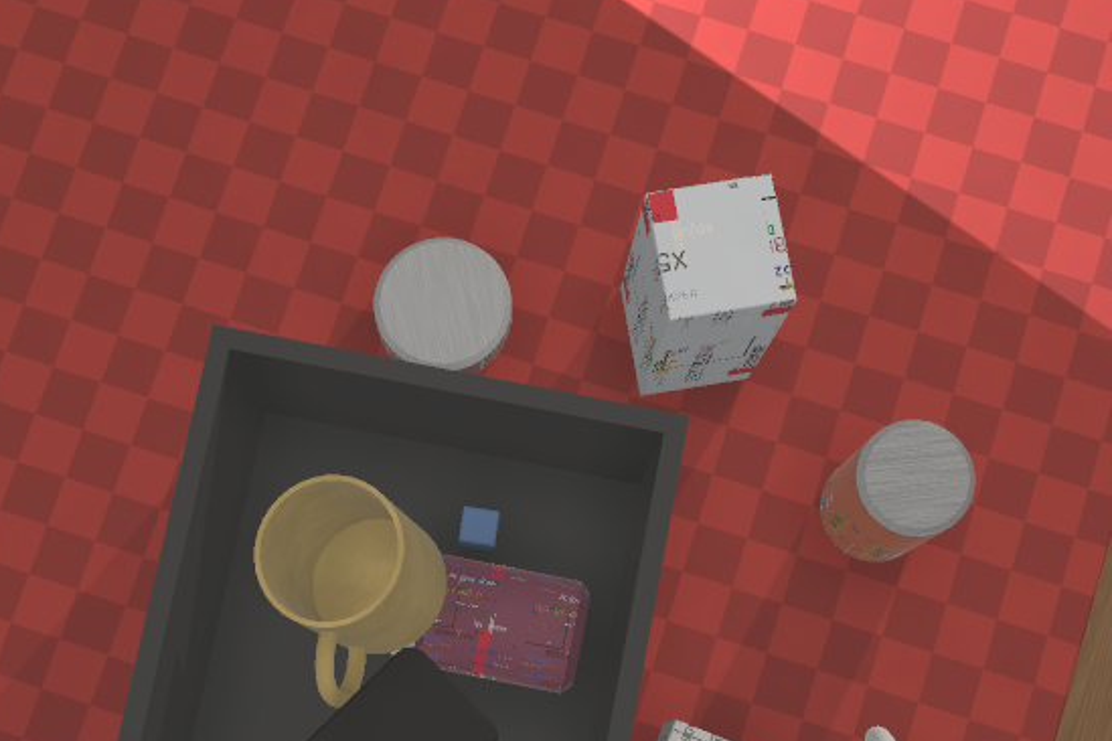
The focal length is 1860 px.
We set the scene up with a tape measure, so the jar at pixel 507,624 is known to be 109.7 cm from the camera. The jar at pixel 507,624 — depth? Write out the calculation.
Depth: about 109.7 cm (given)
There's nothing to calculate: the depth is 109.7 cm.
